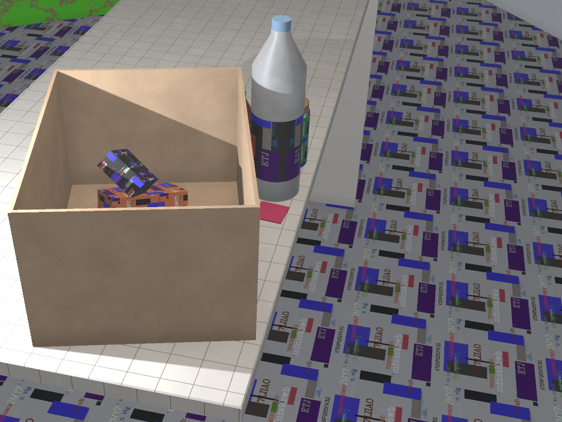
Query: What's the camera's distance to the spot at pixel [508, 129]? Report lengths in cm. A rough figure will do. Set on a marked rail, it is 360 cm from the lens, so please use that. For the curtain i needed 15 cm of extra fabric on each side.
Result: 360
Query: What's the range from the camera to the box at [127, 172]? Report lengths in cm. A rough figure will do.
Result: 110
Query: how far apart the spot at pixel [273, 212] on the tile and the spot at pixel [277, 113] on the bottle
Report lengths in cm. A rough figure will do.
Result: 17
